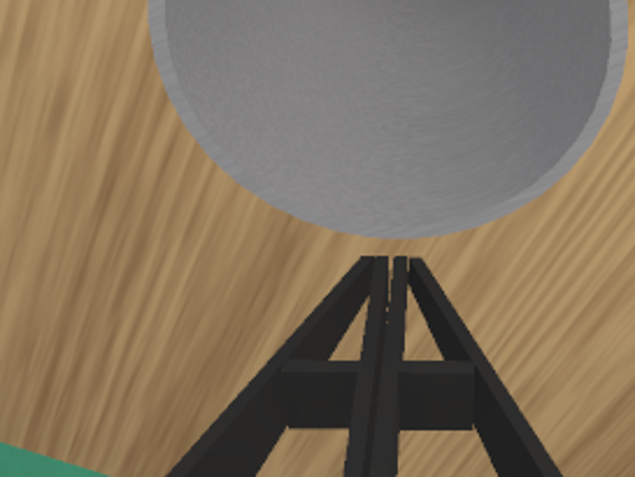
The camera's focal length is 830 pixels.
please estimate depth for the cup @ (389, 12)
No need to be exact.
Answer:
0.23 m
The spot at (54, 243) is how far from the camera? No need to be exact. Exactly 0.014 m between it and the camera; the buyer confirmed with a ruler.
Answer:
Roughly 0.33 m. The 0.014 m figure must have the wrong number or unit.
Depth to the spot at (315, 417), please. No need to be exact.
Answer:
0.09 m
